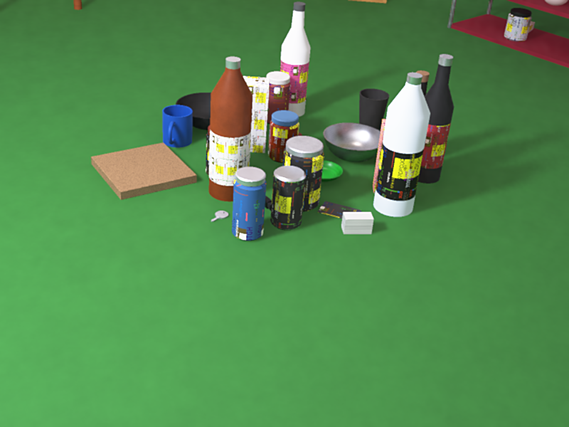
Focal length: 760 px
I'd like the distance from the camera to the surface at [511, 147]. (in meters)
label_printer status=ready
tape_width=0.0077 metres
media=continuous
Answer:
2.02
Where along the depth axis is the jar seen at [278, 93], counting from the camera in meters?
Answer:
1.98
